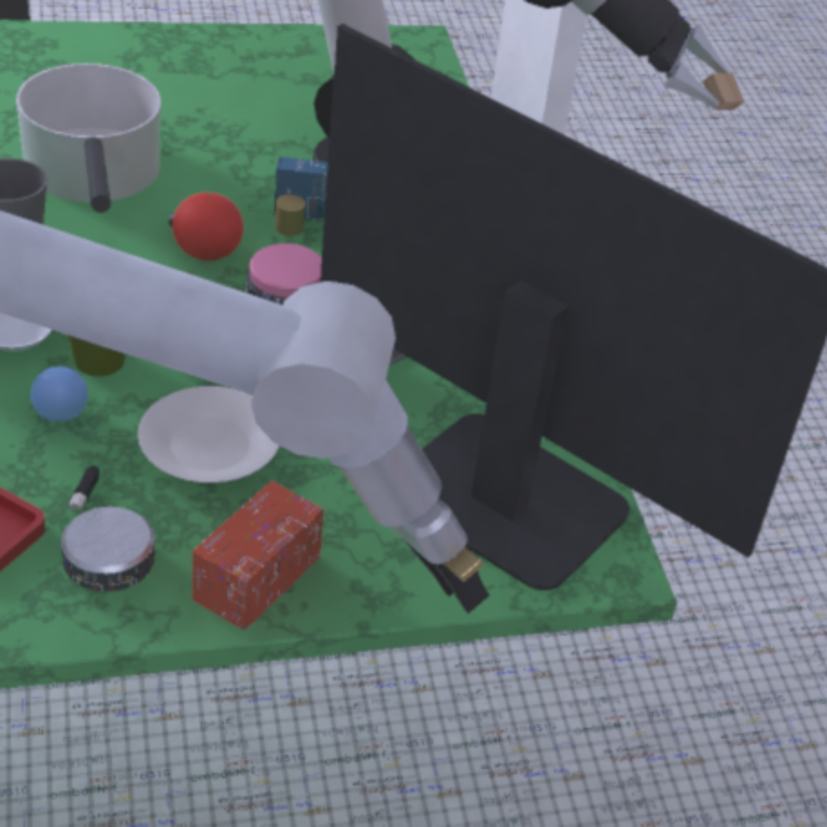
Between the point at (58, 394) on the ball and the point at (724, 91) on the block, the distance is 0.8 m.
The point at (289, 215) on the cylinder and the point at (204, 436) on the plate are 0.38 m apart.
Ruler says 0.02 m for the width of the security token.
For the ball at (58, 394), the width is 0.05 m.
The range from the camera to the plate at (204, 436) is 1.64 m.
